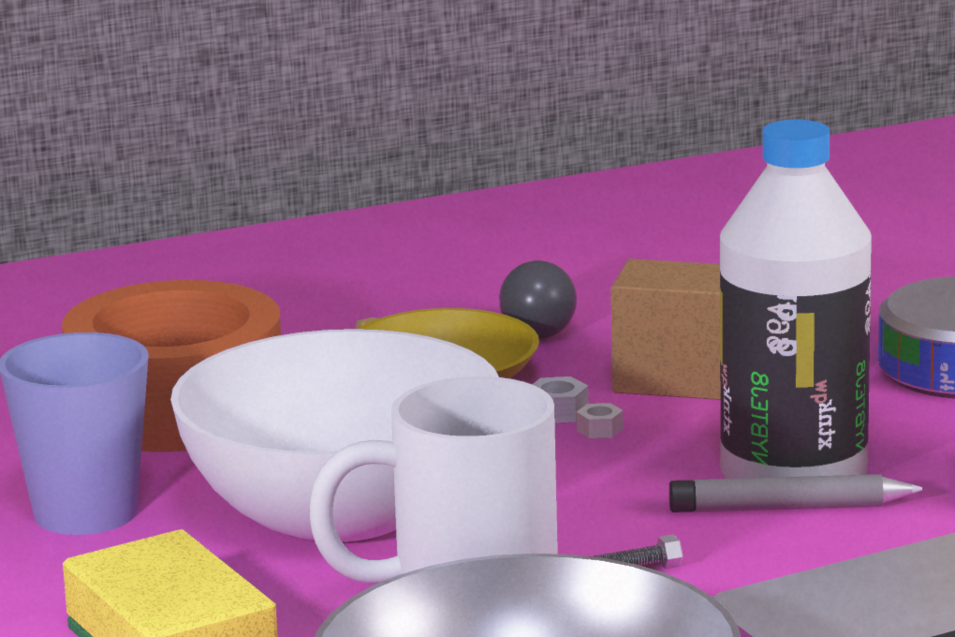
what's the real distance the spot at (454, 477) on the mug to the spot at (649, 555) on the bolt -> Approximately 0.13 meters
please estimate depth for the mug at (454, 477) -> Approximately 1.44 meters
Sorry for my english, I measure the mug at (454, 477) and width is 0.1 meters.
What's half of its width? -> 0.05 meters
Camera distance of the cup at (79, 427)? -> Approximately 1.5 meters
